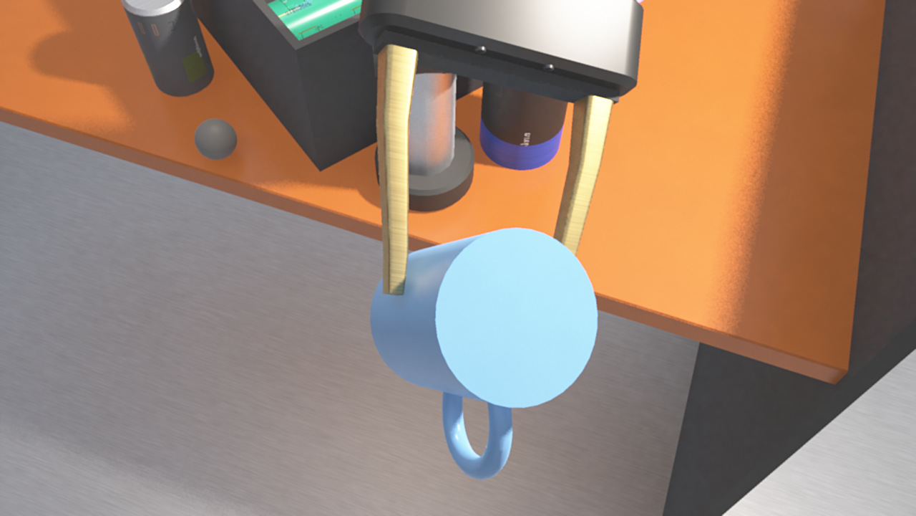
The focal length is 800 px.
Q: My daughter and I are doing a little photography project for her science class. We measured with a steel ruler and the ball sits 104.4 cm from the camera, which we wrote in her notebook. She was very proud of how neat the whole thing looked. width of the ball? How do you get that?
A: Distance ≈ 104.4 cm (your figure)
Edges: (195, 139), (236, 139)
Size in the image = 236 − 195 = 41 px
Physical size = distance × size in the image / focal length = 104.4 × 41 / 800 = 5.4 cm
